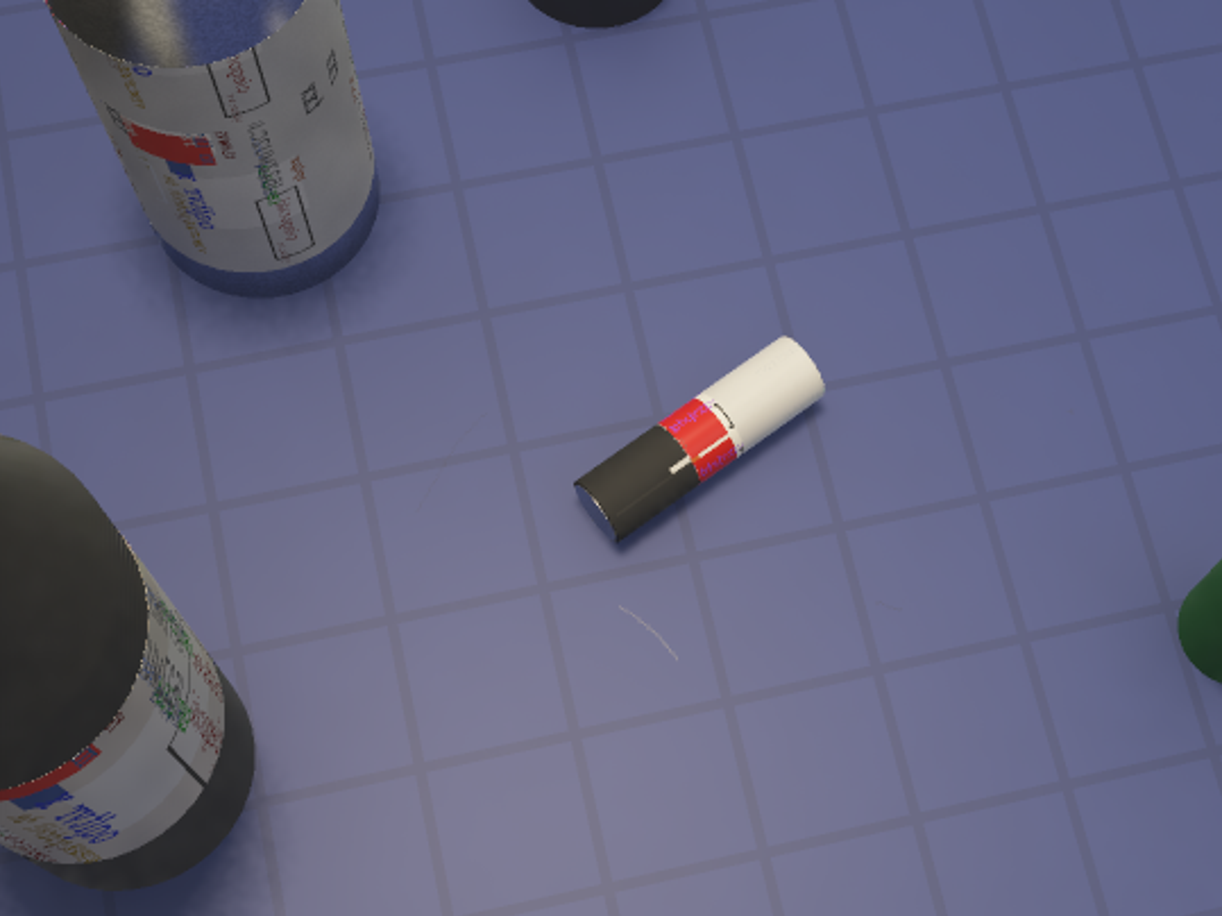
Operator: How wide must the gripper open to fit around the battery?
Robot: approx. 1.8 centimetres
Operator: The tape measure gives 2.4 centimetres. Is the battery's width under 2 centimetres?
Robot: no
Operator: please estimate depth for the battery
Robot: approx. 65.2 centimetres
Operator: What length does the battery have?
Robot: approx. 9.1 centimetres
